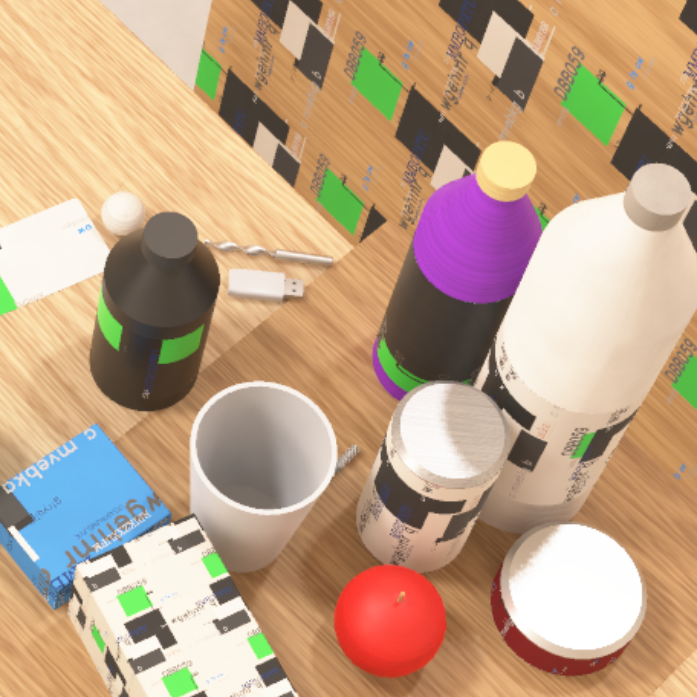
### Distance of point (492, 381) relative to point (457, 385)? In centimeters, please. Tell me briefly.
I get 2 centimetres.

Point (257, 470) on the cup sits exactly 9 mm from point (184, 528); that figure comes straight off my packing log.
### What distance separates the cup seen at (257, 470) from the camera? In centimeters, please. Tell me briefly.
It's 147 centimetres away.

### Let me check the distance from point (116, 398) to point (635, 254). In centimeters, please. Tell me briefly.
~36 centimetres

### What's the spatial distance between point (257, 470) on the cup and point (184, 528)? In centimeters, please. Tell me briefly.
I think there's been a mix-up: it looks like 9 centimetres, not 9 mm.

